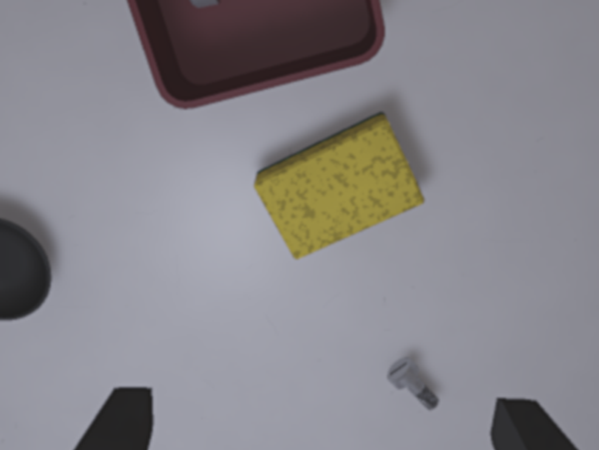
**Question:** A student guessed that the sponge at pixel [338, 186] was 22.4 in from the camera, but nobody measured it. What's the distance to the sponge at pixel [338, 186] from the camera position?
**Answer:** approximately 16.3 in

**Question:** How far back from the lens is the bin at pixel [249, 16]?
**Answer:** approximately 15.6 in

